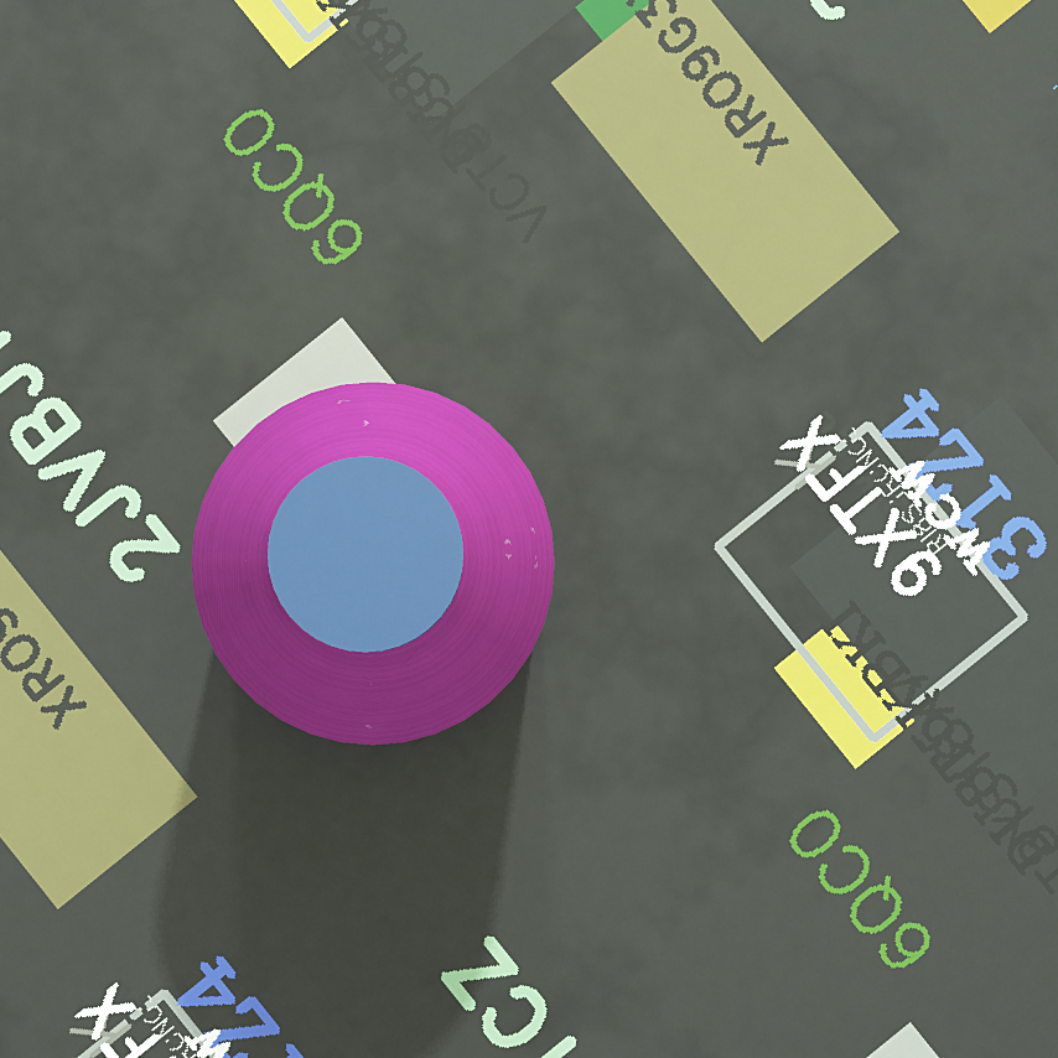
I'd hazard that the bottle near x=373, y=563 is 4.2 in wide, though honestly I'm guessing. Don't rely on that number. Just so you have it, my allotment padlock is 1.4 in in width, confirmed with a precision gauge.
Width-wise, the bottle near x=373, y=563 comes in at 2.3 in.
